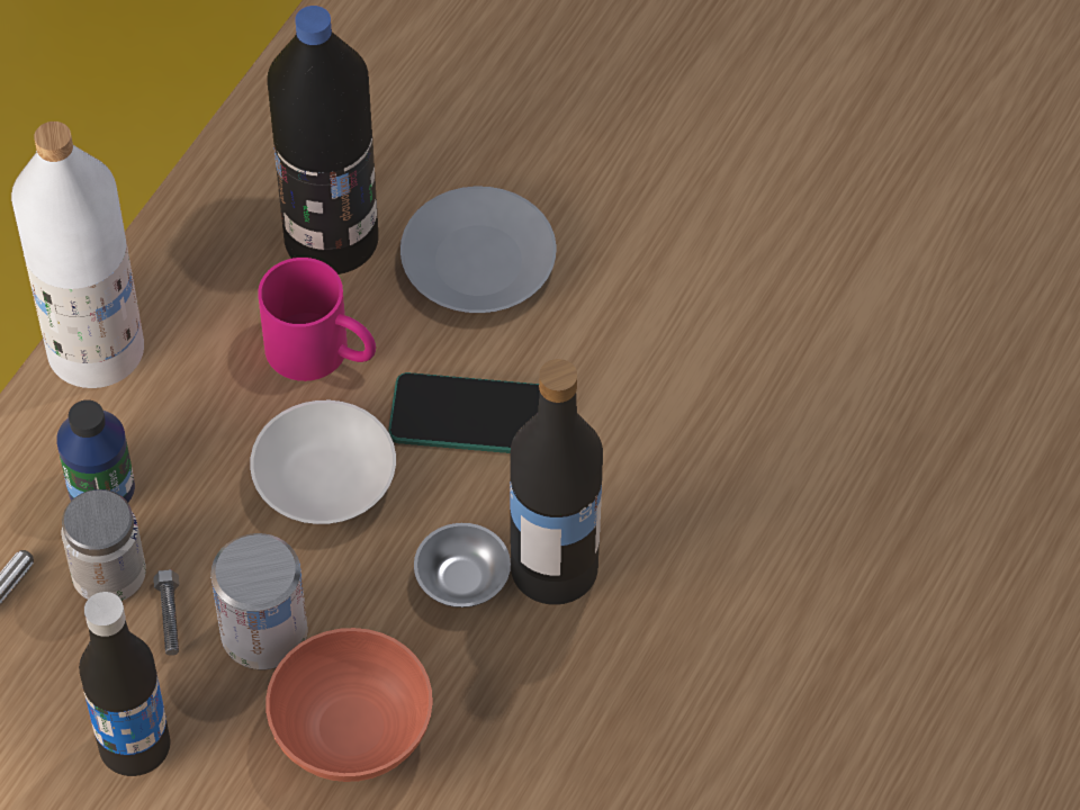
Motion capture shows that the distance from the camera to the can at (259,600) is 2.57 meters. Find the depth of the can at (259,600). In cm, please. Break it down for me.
Distance from the camera ≈ 257.0 cm (your figure)
There's nothing to calculate: the depth is 257.0 cm.
